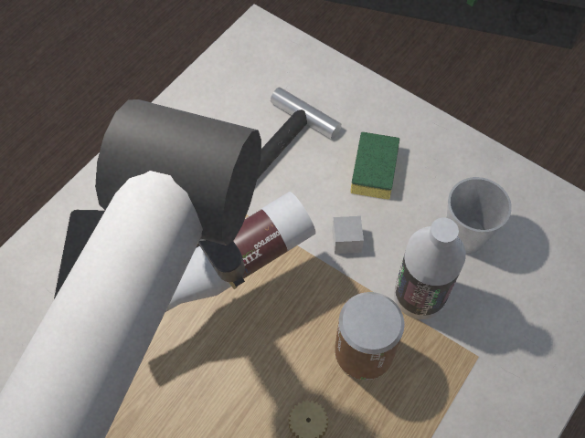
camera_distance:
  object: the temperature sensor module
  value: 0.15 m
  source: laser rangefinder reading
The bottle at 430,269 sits 0.84 m from the camera.
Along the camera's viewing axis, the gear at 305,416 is 0.88 m out.
